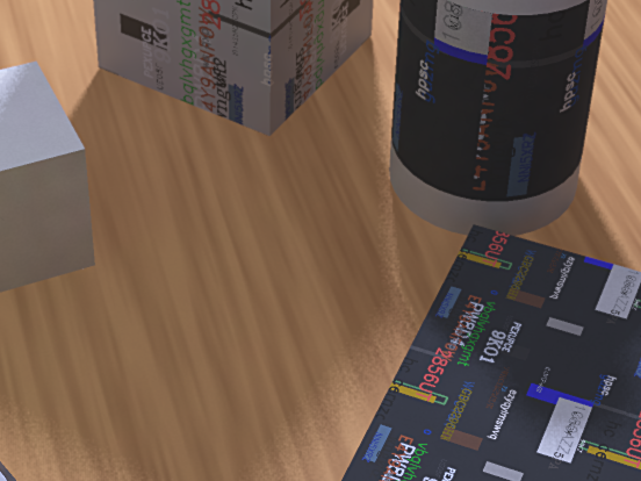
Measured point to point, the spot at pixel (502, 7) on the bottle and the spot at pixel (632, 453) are 0.127 metres apart.
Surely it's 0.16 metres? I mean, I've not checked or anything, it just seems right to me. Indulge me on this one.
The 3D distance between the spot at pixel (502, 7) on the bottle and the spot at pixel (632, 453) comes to 0.127 metres.
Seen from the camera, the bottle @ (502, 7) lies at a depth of 0.47 metres.
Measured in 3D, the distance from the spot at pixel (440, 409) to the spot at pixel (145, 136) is 0.158 metres.
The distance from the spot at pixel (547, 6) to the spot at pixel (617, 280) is 0.086 metres.
